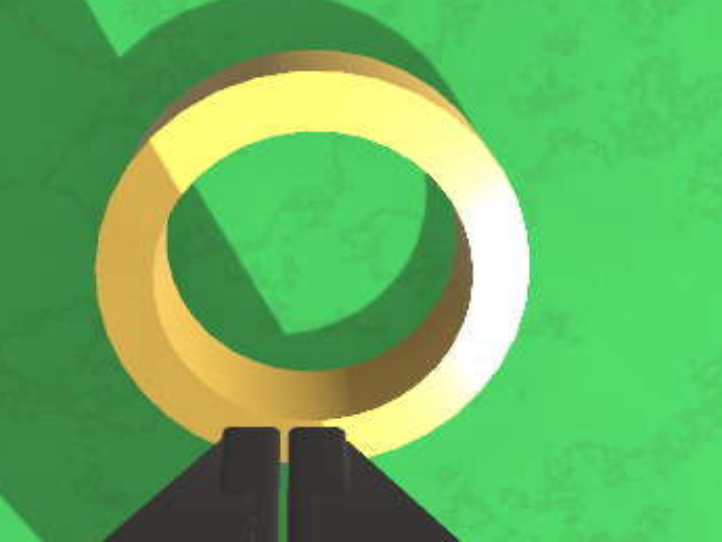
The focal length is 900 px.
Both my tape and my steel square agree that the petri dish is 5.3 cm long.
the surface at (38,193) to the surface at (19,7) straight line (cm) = 4.6
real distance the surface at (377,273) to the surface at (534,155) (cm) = 5.1
